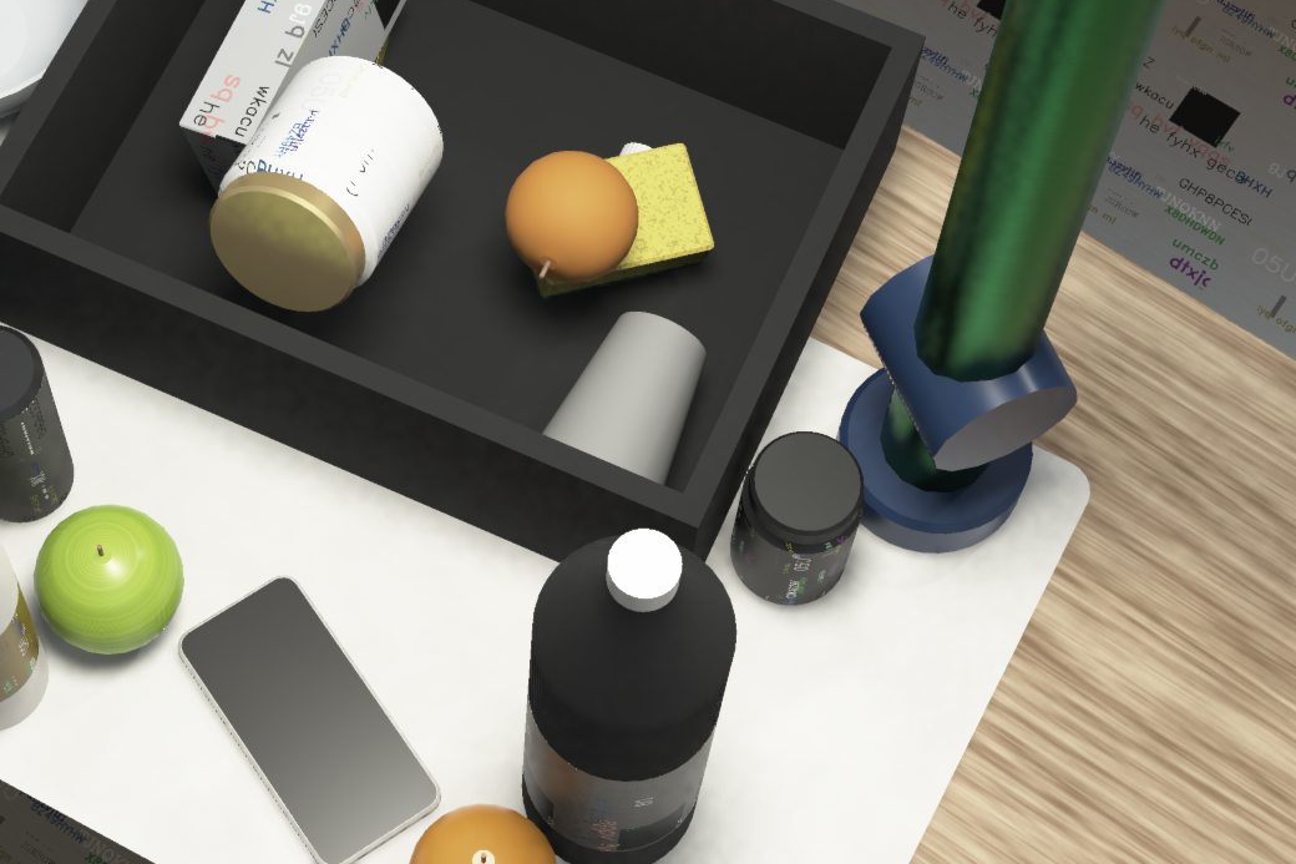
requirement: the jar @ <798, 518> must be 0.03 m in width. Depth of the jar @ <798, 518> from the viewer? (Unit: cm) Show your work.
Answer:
Actual span ~ 5.9 cm
Opposite edges: (739, 500), (855, 535)
Span in the image = sqrt((855 - 739)**2 + (535 - 500)**2) = 121 px
Focal length ~ 2970 px
Depth = focal length * actual span / span in the image = 2970 * 5.9 / 121 = 144.8 cm
